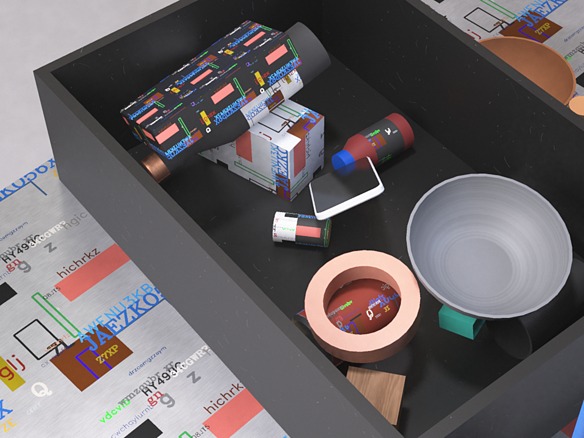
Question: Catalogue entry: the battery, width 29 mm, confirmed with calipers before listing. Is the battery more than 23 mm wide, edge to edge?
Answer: Yes.

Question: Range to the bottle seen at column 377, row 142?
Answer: Around 1217 mm.

